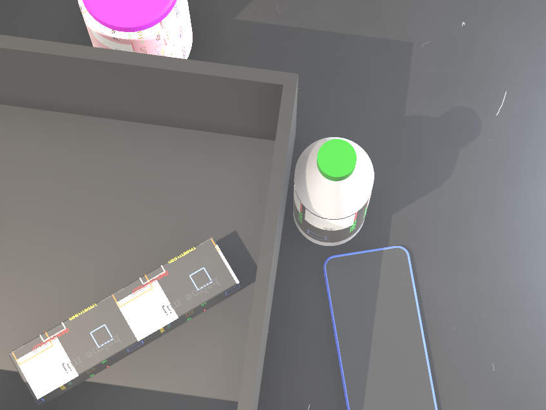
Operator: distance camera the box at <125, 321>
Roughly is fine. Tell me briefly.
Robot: The box at <125, 321> sits 4 ft from the camera.
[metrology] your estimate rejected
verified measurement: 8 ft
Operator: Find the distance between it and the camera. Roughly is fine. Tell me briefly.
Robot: Measured from the camera, the box at <125, 321> is 8 ft away.
